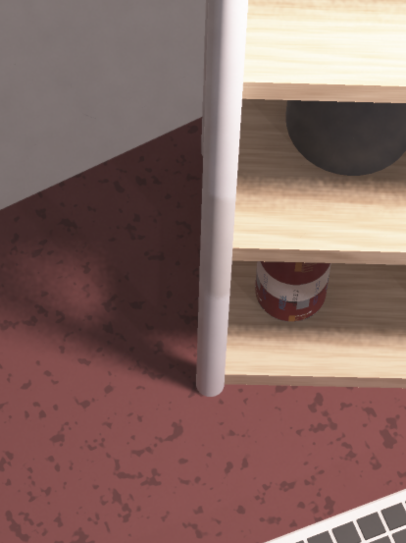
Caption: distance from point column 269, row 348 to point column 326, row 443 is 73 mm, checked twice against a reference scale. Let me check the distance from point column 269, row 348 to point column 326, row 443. 73 mm.
